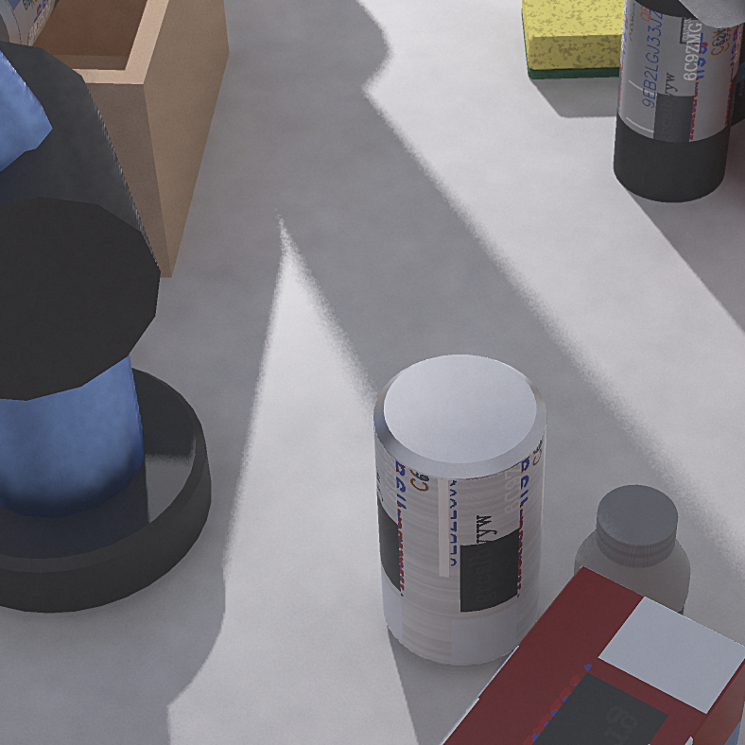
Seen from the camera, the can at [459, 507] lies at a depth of 68.9 cm.
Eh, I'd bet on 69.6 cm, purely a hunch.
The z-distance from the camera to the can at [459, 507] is 68.9 cm.
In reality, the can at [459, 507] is 6.3 cm wide.
